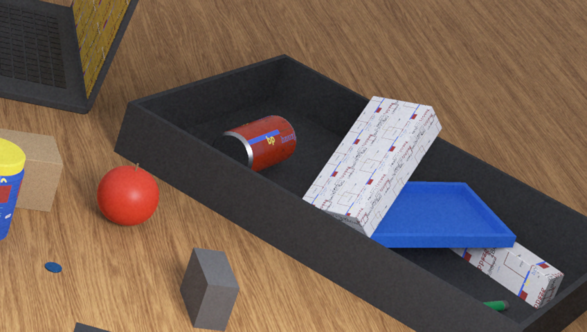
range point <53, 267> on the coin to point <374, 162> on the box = 45cm.
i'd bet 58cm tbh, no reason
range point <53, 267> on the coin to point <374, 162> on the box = 45cm.
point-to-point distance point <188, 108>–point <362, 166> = 31cm.
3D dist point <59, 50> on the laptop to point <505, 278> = 73cm.
